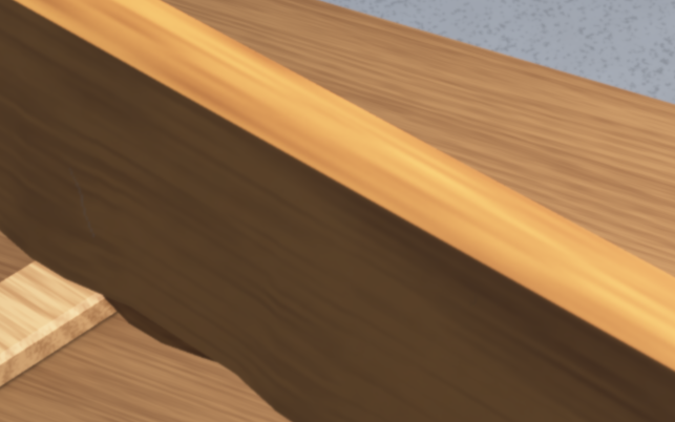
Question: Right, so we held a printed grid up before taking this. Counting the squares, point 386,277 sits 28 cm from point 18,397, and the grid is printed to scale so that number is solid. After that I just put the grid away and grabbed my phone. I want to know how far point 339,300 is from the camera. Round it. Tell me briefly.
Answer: Depth: 68 cm.

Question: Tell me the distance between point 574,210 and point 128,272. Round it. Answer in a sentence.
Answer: I get 28 cm.

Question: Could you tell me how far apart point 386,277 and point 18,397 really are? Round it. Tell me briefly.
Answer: 28 cm

